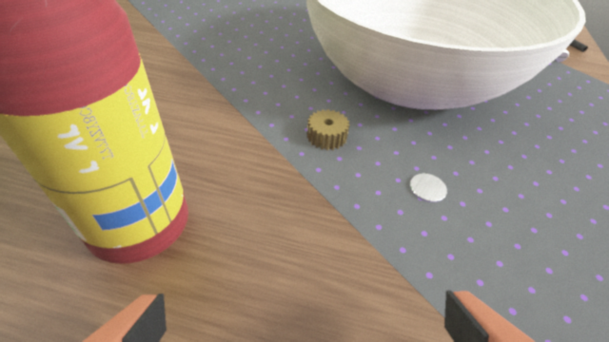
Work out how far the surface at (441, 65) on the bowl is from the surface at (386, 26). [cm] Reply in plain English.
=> The direct distance between the surface at (441, 65) on the bowl and the surface at (386, 26) works out to 15.7 cm.
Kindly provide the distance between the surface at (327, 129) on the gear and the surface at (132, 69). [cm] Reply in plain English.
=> Going straight from the surface at (327, 129) on the gear to the surface at (132, 69) covers 13 cm.
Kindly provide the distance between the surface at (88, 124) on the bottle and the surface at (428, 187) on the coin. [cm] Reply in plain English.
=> The Euclidean distance from the surface at (88, 124) on the bottle to the surface at (428, 187) on the coin measures 17.6 cm.
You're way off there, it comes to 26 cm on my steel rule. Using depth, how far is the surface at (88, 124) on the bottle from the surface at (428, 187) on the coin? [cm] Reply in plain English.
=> Going straight from the surface at (88, 124) on the bottle to the surface at (428, 187) on the coin covers 26 cm.
